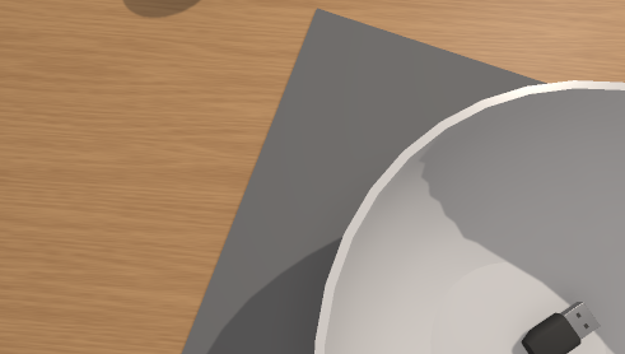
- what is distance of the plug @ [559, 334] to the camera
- approx. 20 cm
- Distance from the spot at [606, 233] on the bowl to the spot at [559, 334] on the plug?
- approx. 5 cm
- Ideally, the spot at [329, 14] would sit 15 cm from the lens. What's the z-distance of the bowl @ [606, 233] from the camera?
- approx. 21 cm
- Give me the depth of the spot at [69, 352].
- approx. 19 cm
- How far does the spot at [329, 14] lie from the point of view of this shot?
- approx. 24 cm
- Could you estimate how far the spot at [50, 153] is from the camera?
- approx. 21 cm
